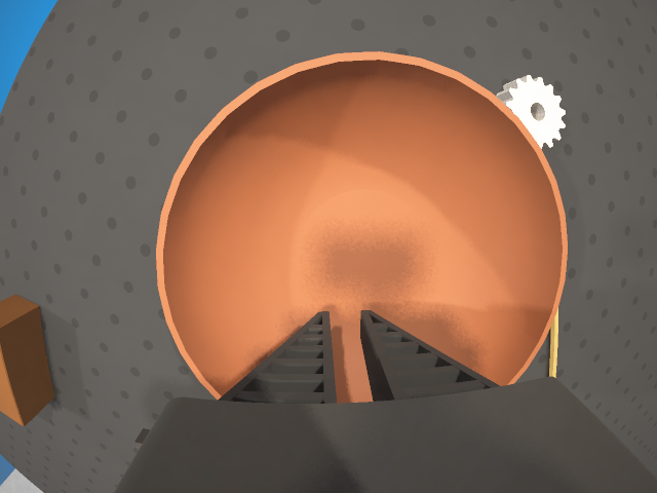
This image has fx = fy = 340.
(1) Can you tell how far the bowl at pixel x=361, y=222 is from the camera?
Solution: 0.152 m.
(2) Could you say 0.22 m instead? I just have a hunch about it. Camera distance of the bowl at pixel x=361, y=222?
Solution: 0.152 m.
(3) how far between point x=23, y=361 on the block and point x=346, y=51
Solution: 0.268 m.
